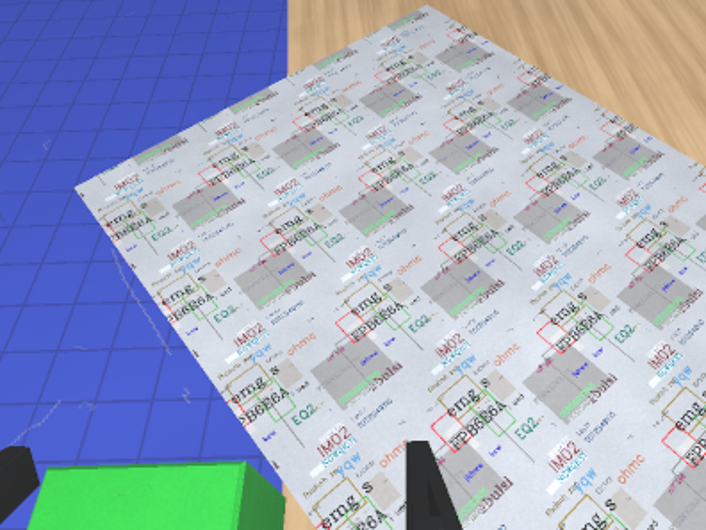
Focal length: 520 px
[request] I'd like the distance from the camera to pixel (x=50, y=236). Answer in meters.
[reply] 0.226
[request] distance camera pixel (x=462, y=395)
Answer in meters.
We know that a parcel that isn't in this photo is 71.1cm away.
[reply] 0.166
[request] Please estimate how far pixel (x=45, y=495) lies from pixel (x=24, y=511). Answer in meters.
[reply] 0.058
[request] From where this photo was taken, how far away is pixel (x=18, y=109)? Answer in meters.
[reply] 0.278
